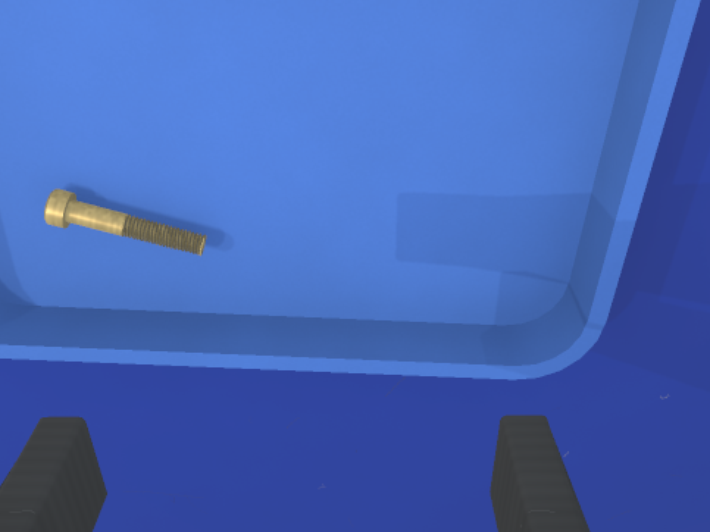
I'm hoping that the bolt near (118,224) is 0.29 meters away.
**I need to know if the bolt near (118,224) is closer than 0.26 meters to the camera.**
Yes

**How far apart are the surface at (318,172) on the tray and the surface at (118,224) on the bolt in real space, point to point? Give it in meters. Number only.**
0.05

